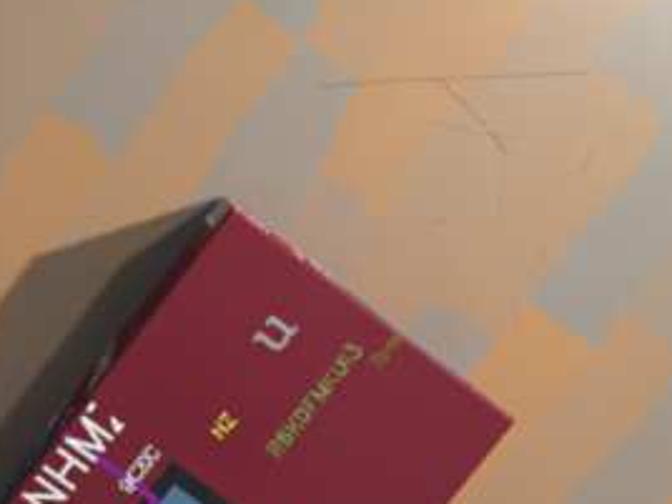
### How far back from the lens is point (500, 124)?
19.4 cm.

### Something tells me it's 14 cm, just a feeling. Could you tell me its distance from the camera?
19.4 cm.

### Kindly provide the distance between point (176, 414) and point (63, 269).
4.5 cm.

